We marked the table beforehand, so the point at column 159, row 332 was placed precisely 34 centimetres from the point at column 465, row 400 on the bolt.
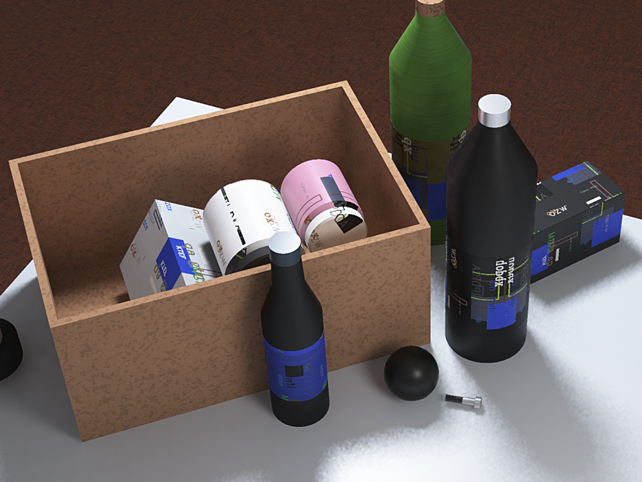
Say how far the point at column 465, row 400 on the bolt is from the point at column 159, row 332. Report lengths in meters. 0.34
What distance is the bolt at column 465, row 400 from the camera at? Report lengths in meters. 1.49
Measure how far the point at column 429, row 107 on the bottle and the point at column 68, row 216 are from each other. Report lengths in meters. 0.45
